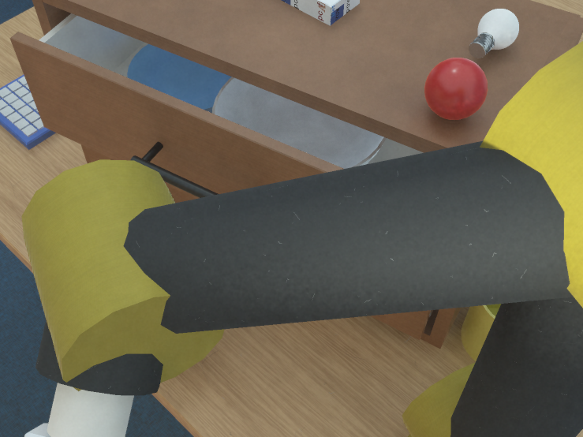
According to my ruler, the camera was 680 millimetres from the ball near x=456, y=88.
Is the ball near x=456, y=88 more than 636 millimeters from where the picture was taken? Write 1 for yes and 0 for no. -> 1
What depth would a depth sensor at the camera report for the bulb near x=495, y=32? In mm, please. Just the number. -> 760
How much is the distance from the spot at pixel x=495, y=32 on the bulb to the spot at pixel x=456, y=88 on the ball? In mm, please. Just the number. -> 123
